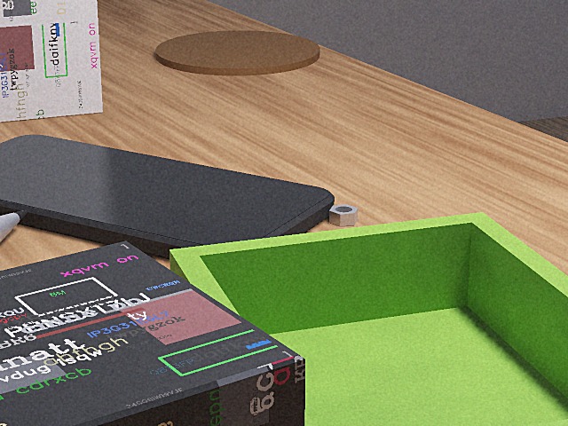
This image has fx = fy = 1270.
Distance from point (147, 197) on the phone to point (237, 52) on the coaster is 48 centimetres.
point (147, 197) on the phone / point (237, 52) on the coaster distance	48 centimetres
